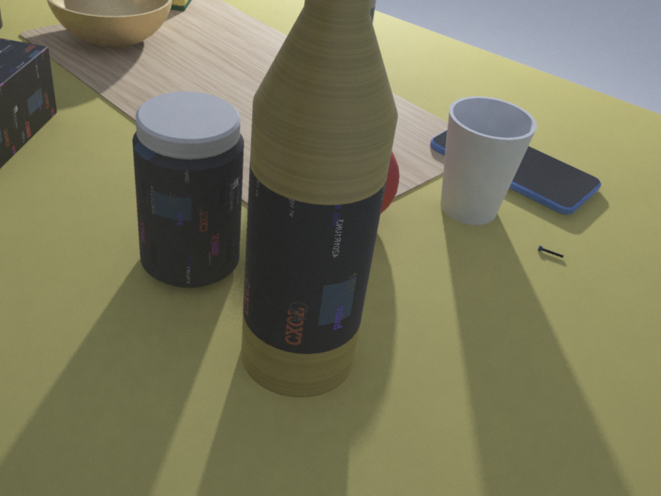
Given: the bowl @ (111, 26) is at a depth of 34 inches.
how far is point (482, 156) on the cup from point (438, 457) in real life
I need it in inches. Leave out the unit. 11
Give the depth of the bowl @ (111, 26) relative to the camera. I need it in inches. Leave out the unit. 34
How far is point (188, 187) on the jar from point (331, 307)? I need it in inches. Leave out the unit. 5.6
